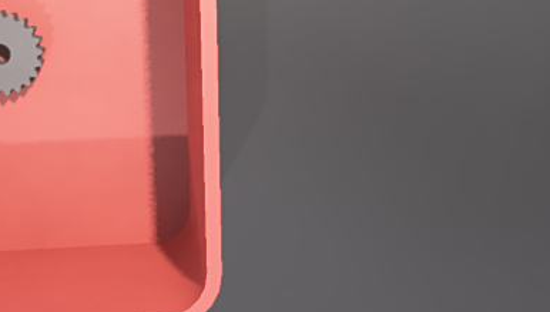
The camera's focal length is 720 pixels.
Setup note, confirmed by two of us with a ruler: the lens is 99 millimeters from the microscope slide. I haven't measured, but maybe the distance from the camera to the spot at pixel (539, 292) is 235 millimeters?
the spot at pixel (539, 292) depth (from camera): 402 millimeters
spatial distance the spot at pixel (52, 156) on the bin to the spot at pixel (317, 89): 130 millimeters
